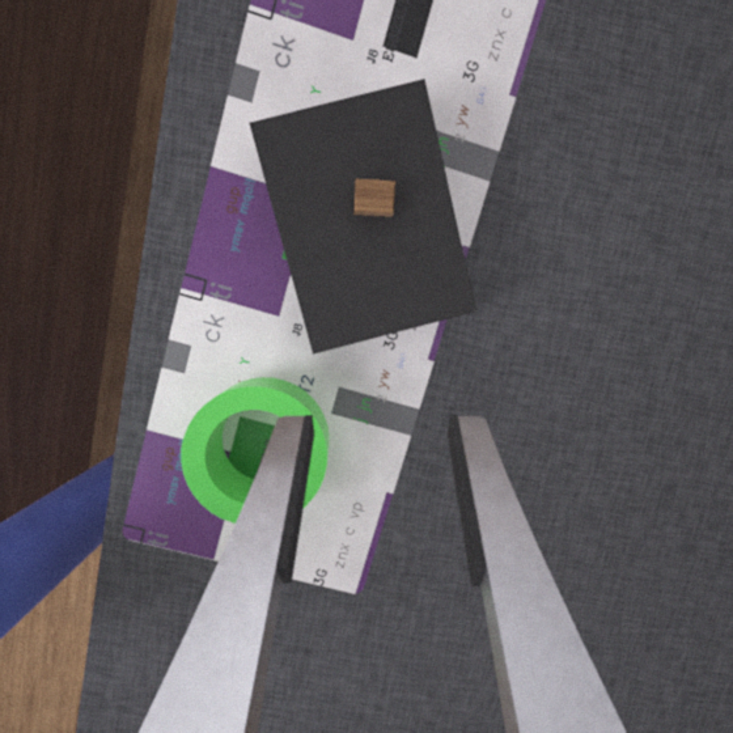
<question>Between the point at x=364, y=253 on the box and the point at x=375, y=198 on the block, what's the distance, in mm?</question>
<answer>38</answer>
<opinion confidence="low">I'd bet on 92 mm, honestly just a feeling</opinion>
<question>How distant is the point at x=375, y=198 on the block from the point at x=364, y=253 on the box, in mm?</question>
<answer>38</answer>
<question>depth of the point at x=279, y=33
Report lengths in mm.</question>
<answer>342</answer>
